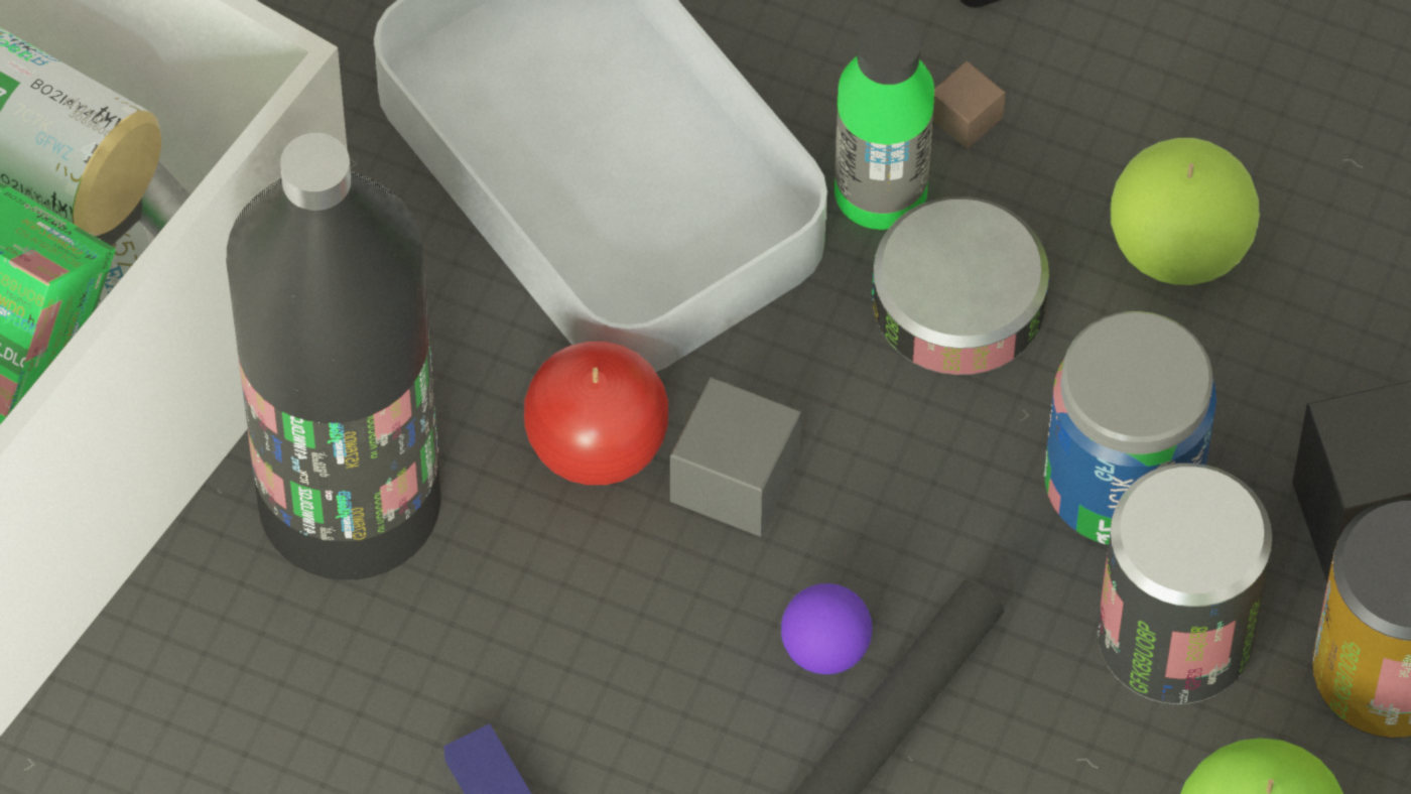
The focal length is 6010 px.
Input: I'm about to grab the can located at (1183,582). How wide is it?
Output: 7 cm
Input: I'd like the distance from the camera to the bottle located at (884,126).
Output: 288 cm
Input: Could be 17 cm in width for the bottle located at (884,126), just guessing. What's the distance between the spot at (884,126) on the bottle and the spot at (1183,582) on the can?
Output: 29 cm
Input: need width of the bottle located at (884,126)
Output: 5 cm
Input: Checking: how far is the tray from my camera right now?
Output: 298 cm
